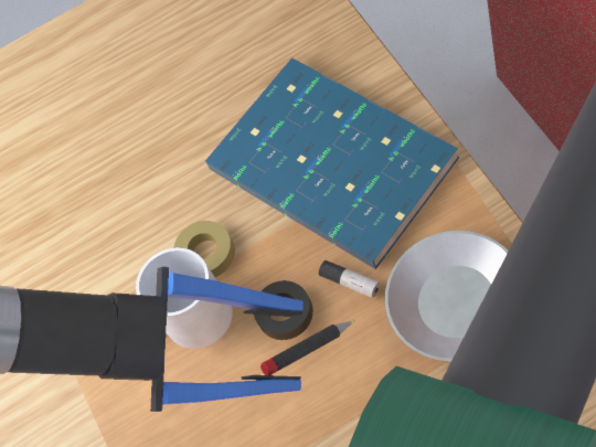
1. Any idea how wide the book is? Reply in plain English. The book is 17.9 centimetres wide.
17.9 centimetres, going by the figure you gave.
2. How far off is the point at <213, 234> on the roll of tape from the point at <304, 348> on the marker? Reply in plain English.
Straight line: 38.8 centimetres.
